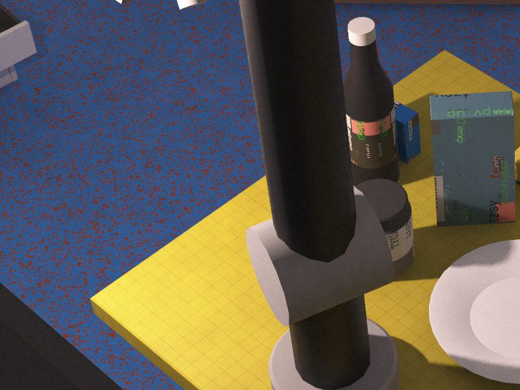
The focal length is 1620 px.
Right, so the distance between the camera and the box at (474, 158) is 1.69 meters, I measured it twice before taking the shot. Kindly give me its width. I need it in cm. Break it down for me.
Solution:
Distance from the camera ≈ 169.0 cm, as given
Edges: (433, 161), (514, 156)
Size in the image = √((514 − 433)² + (161 − 156)²) = 81 px
True size = distance from the camera × size in the image / focal length = 169.0 × 81 / 1620 = 8.4 cm
